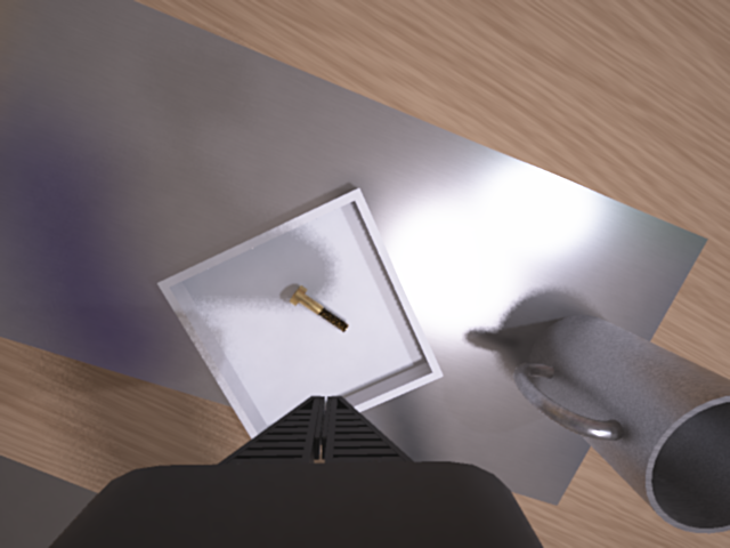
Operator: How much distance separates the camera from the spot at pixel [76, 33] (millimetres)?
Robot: 220
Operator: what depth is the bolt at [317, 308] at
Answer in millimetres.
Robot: 249
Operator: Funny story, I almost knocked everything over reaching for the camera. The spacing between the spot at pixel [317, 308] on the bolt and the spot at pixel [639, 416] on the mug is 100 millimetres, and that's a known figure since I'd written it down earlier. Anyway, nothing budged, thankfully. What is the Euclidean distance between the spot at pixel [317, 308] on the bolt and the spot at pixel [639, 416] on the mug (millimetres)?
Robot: 100
